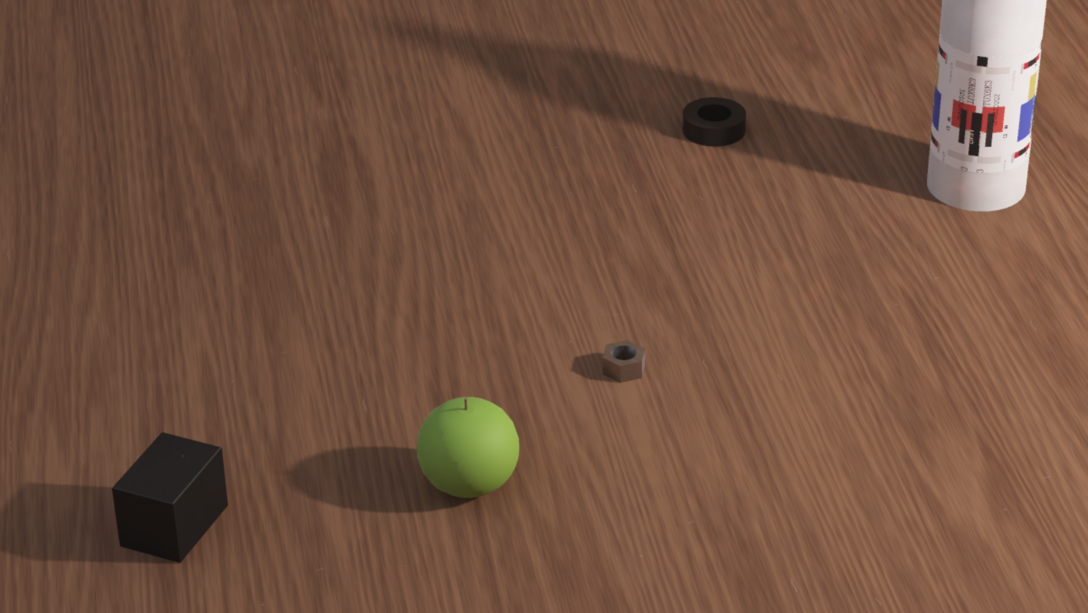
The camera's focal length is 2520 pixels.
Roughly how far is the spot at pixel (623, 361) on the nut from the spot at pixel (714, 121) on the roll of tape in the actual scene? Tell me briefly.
39 cm

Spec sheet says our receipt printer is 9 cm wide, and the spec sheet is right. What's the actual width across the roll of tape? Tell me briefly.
Approximately 6 cm.

